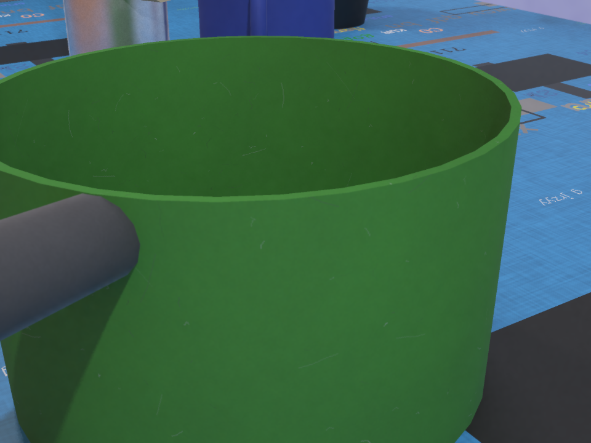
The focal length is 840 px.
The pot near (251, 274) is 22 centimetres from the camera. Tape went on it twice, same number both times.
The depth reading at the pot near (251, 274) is 22 centimetres.
